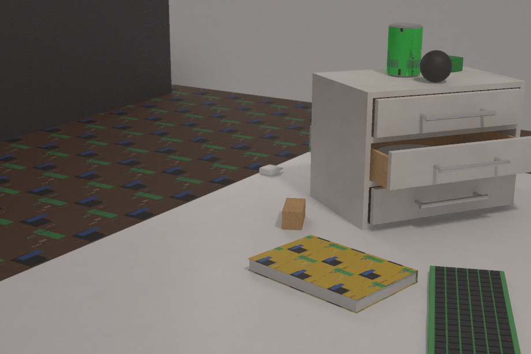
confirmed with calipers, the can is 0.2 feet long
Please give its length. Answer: 0.2 feet
